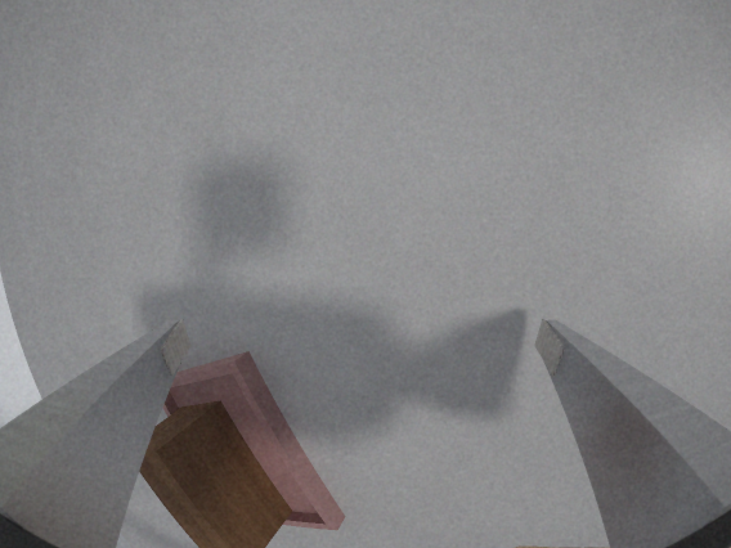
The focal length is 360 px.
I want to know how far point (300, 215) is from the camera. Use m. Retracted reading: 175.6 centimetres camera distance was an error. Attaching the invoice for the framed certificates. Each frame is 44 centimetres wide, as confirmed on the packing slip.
0.125
